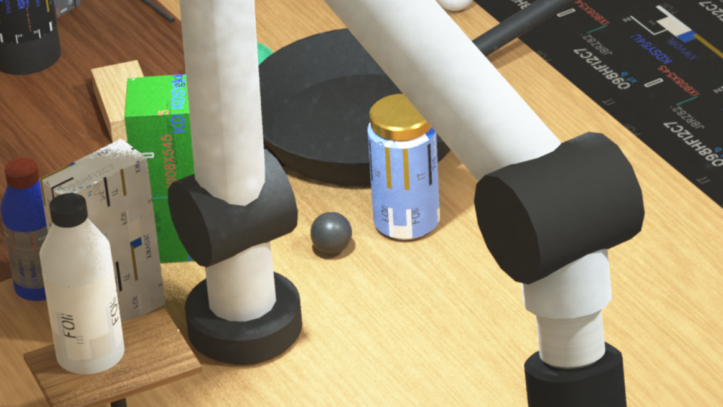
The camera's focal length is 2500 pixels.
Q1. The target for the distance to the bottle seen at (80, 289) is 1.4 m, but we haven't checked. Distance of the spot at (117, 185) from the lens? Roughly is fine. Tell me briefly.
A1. Estimated at 2.2 m.

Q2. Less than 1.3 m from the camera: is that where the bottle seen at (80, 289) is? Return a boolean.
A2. false

